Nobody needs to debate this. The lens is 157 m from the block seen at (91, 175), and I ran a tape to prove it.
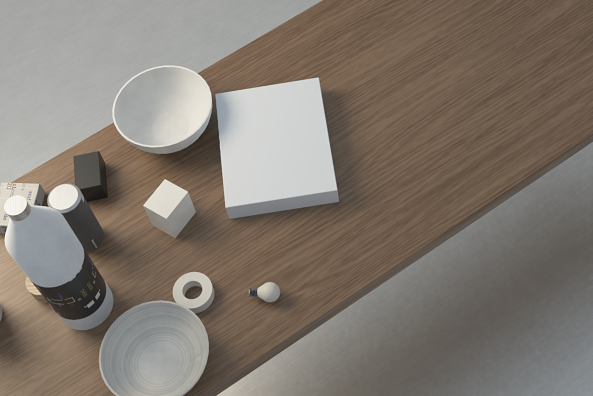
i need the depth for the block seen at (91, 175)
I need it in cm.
I think there's been a mix-up: it looks like 157 centimeters, not 157 m.

